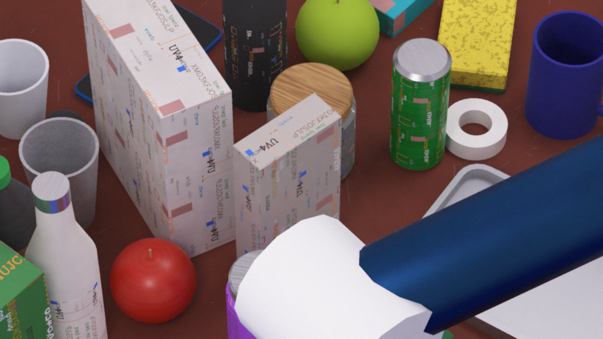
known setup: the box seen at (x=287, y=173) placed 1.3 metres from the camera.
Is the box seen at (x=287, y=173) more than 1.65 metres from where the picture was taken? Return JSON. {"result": false}
